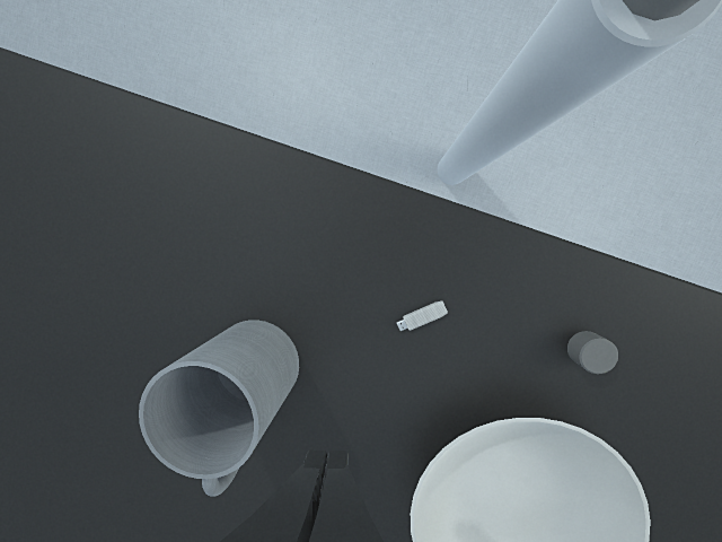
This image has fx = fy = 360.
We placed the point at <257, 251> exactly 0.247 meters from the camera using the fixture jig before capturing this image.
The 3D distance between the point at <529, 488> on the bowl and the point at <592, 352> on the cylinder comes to 0.107 meters.
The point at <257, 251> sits 0.247 meters from the camera.
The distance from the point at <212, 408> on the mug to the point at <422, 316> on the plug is 0.149 meters.
